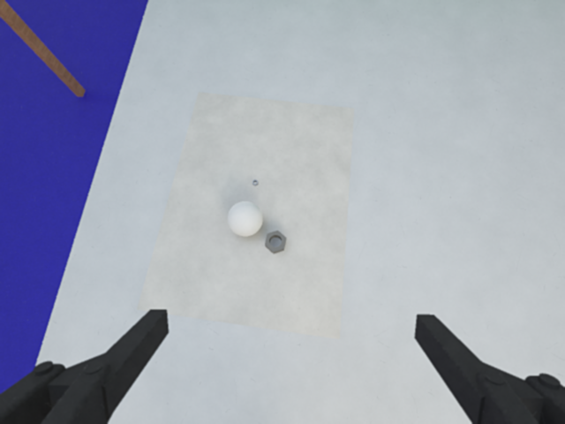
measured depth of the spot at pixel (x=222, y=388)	41.7 cm
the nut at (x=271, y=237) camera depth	47.5 cm
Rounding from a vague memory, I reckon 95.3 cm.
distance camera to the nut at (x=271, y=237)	47.5 cm
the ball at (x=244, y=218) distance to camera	44.1 cm
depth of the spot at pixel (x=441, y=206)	50.6 cm
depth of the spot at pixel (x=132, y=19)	196.5 cm
